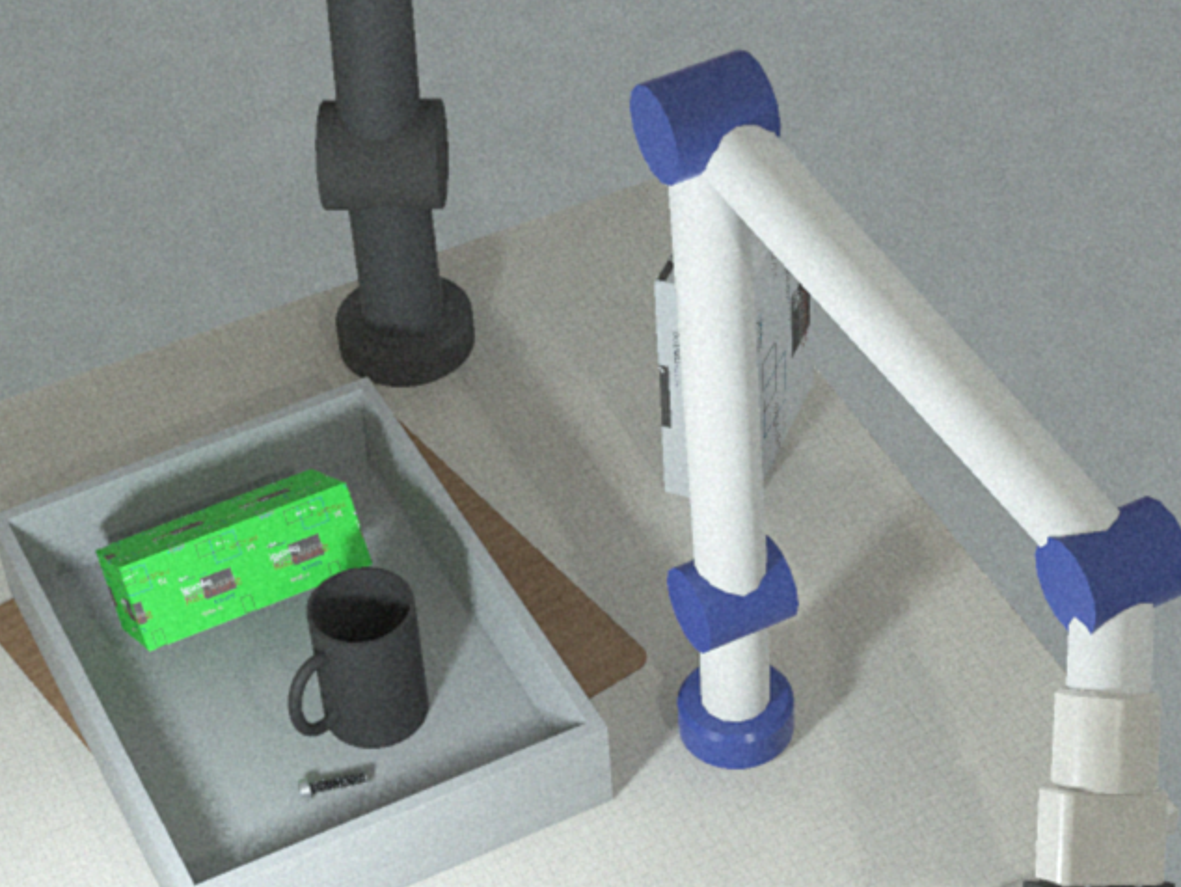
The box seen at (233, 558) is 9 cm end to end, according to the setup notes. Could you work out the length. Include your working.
Physical size: about 9.0 cm, as given
There's nothing to calculate: the length is 9.0 cm.
